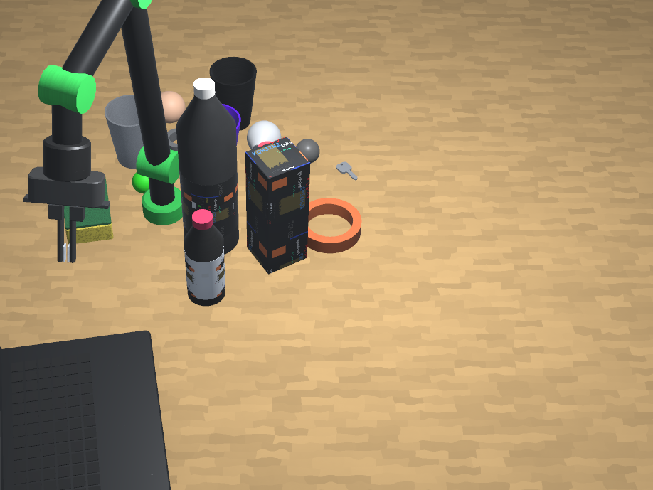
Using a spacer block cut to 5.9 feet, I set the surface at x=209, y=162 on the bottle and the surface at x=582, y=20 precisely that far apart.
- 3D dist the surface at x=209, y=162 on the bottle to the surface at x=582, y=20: 5.9 feet
